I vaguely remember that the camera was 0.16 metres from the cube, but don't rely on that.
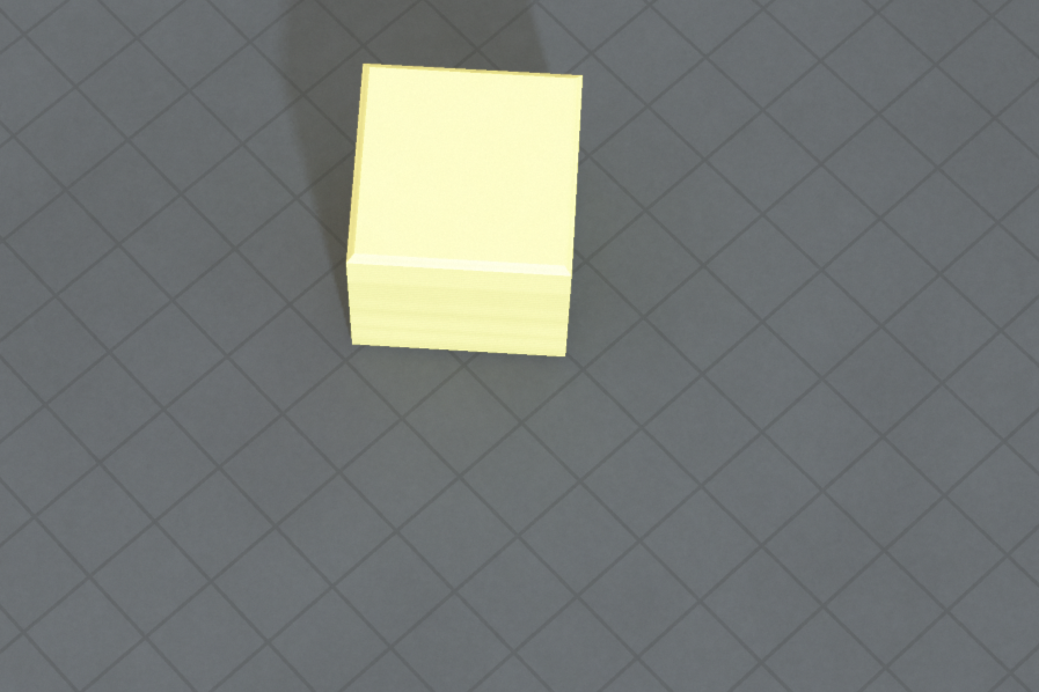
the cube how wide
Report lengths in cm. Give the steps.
Distance ~ 40.7 cm
Edges: (350, 203), (574, 216)
Apparent span = sqrt((574 - 350)**2 + (216 - 203)**2) = 224 px
Focal length ~ 3360 px
Actual span = distance * apparent span / focal length = 40.7 * 224 / 3360 = 2.7 cm
